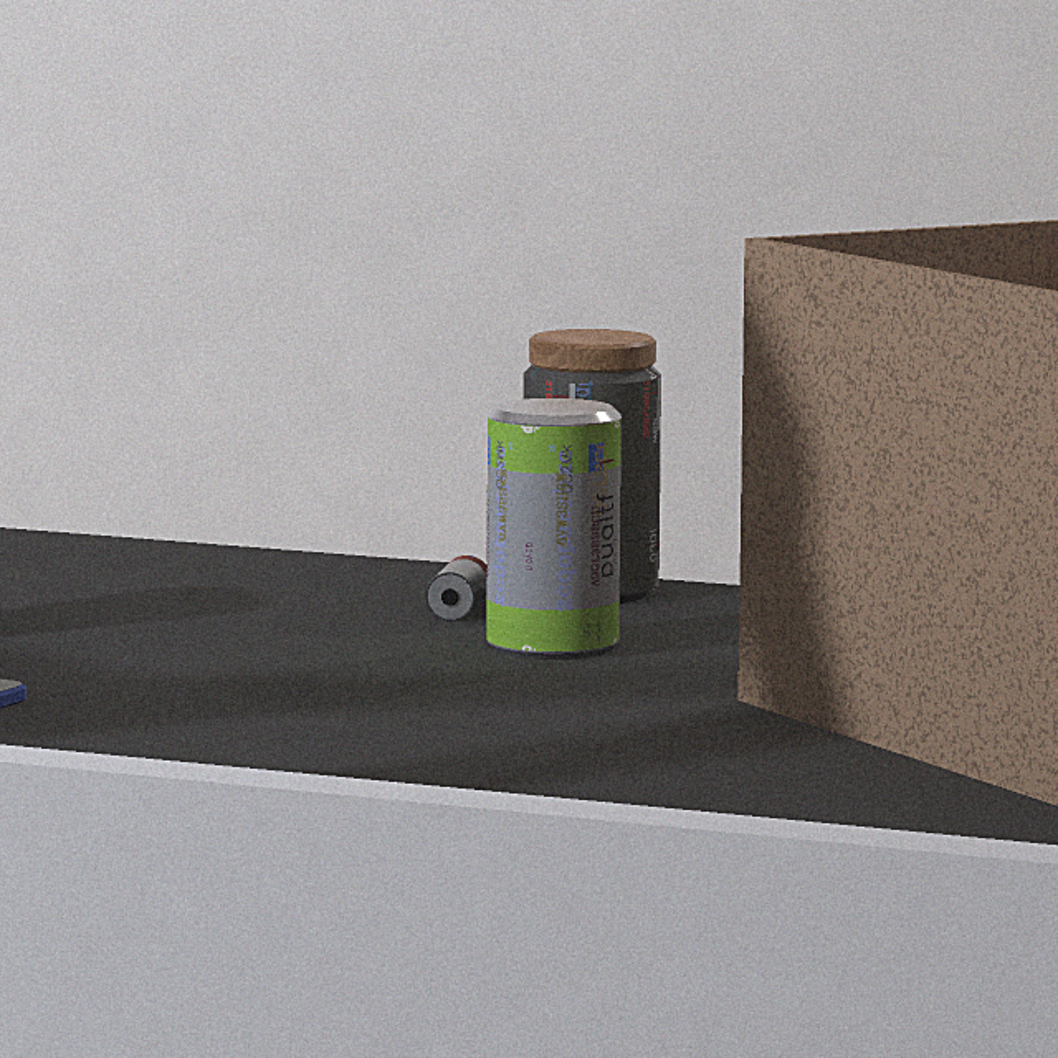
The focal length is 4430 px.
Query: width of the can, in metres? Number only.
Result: 0.06
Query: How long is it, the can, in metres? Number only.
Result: 0.13
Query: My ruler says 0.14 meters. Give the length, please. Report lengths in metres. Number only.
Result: 0.14
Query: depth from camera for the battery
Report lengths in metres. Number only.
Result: 2.49
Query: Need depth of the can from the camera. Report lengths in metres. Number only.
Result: 2.38
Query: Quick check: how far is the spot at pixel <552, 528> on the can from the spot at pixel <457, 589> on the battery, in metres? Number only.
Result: 0.13
